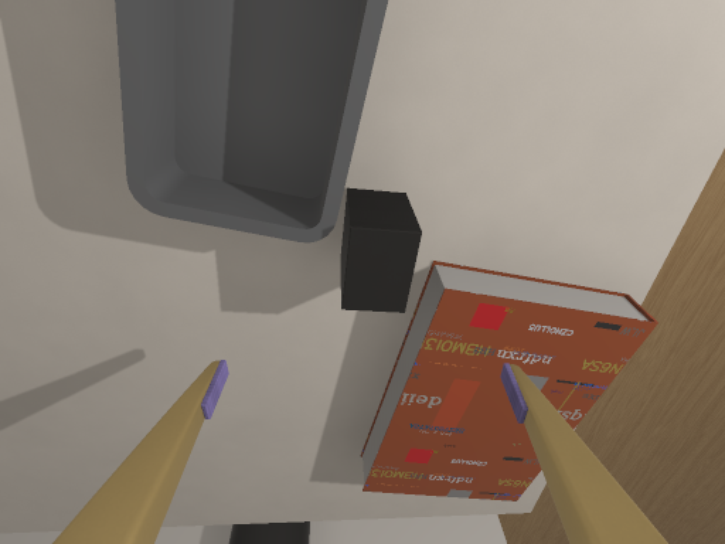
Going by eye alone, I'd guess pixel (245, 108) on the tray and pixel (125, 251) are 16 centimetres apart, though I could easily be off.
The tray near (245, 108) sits 18 centimetres from the camera.
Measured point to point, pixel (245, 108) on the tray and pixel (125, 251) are 11 centimetres apart.
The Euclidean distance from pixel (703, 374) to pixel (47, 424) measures 188 centimetres.
